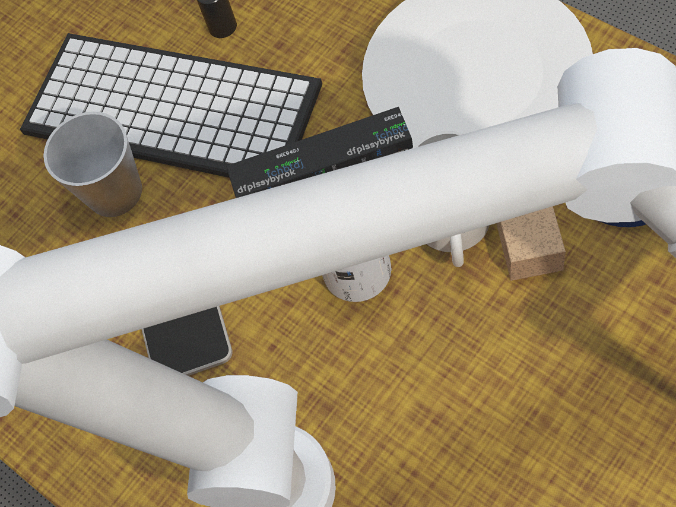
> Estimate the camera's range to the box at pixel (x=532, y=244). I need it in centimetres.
95.4
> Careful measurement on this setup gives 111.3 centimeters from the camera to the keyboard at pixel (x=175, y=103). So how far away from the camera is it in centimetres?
111.3
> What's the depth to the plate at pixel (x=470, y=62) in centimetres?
109.6
